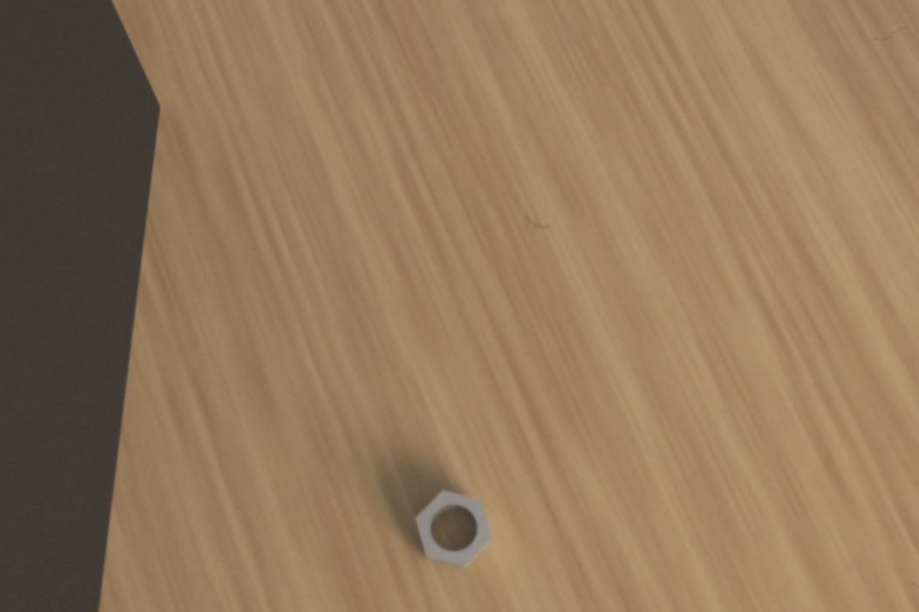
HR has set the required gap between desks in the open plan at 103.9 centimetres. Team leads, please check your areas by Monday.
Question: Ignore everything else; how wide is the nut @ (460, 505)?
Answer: around 1.5 centimetres

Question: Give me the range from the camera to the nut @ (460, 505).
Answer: around 19.7 centimetres

